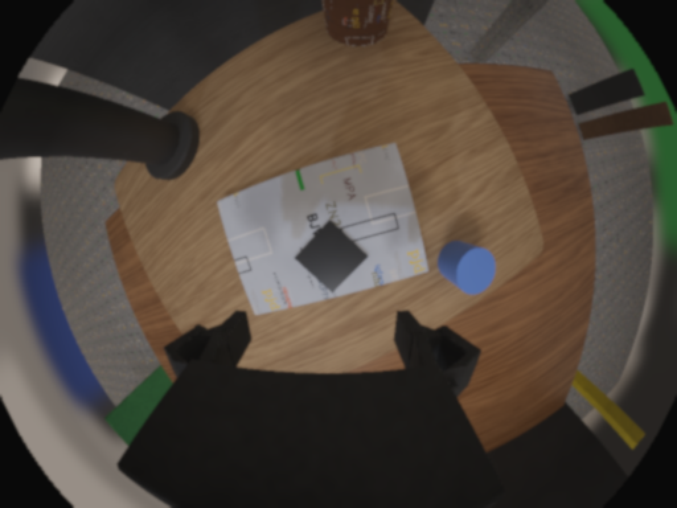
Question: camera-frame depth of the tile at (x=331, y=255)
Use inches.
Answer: 8.4

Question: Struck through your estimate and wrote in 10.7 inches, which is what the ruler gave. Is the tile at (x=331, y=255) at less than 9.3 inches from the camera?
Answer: no

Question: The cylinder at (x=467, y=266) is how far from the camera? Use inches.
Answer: 9.1

